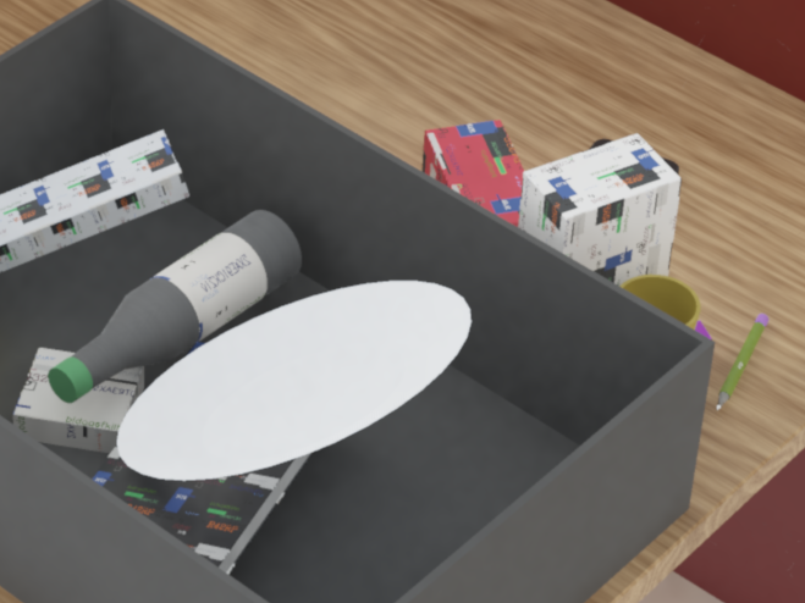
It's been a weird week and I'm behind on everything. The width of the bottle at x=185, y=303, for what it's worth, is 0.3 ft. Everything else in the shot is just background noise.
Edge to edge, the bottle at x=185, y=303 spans 0.3 ft.
